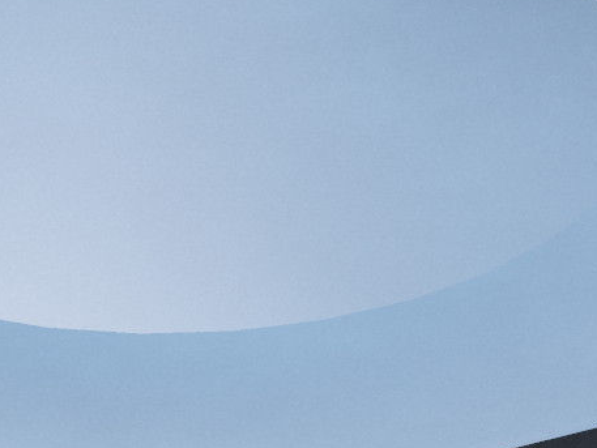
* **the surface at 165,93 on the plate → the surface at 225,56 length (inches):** 0.6
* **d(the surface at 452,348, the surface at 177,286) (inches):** 1.9
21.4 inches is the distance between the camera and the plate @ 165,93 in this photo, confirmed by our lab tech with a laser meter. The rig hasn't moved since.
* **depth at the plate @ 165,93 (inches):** 21.4
